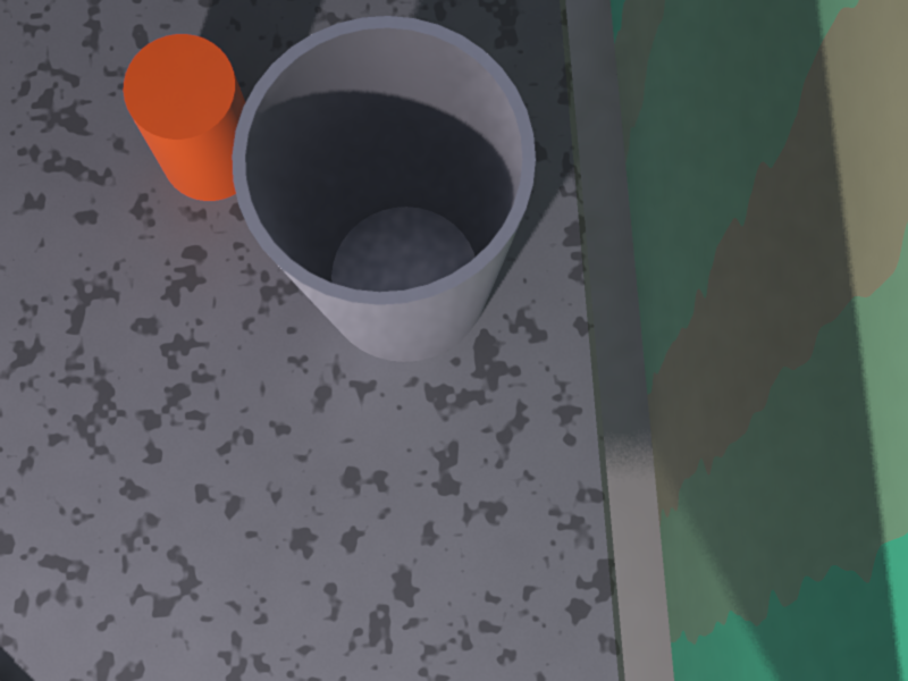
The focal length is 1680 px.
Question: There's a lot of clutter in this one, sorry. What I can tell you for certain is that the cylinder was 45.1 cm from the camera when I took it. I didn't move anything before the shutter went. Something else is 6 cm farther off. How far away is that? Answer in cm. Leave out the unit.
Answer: 51.1

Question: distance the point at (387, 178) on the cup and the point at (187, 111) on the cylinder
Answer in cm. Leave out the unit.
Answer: 6

